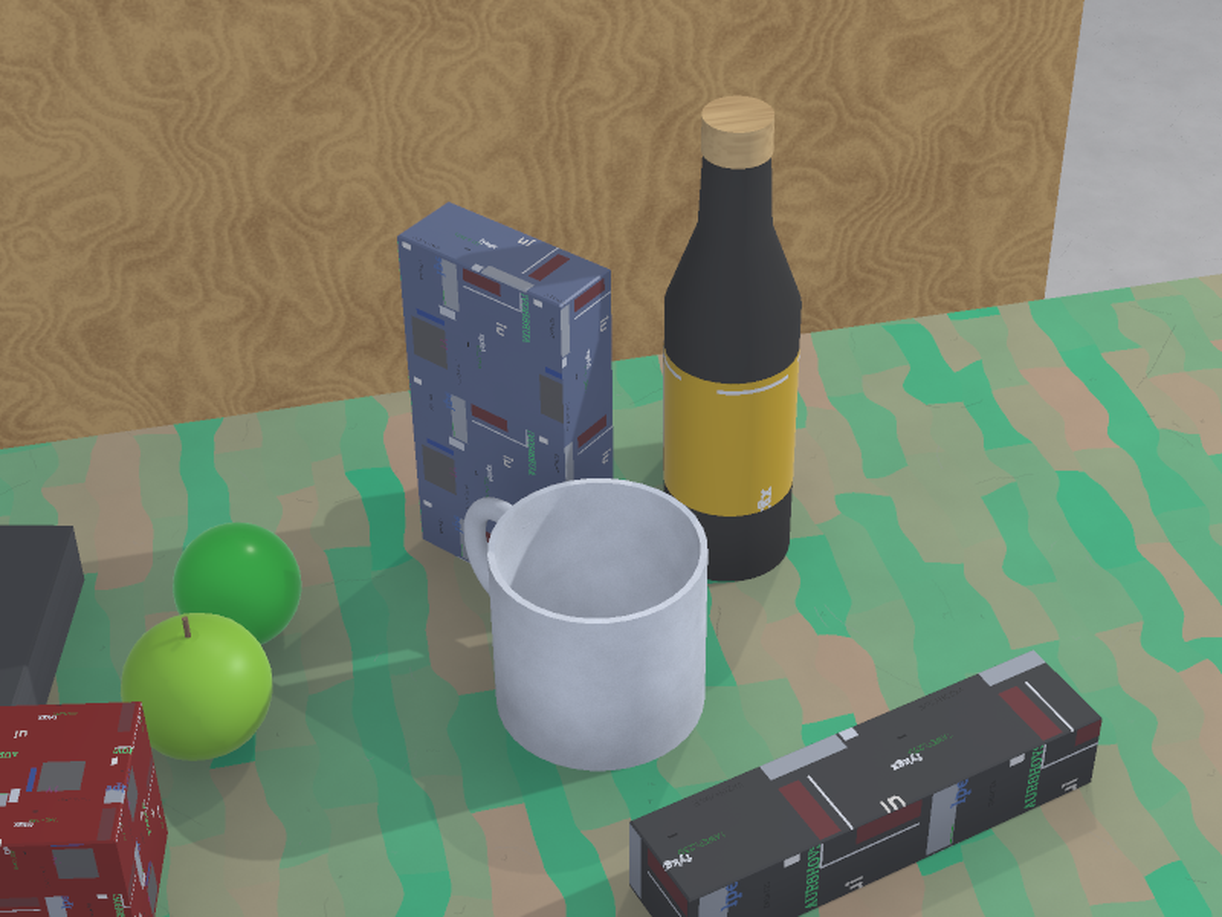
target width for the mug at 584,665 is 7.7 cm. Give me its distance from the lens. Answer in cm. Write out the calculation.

Real size ≈ 9.0 cm
Edge pixels: (494, 644), (705, 603)
Size in pixels = √((705 - 494)² + (644 - 603)²) = 215 px
Focal length ≈ 2240 px
Depth = focal length · real size / size in pixels = 2240 · 9.0 / 215 = 93.8 cm
